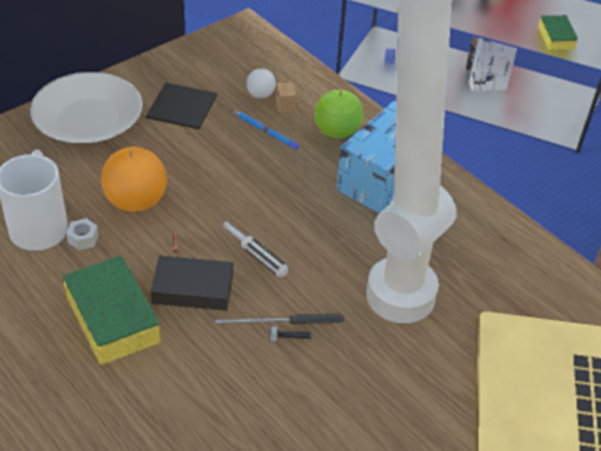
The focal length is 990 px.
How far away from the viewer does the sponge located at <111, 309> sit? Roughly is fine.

42 inches.

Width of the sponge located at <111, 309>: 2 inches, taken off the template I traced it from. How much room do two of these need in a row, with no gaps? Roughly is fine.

4 inches.

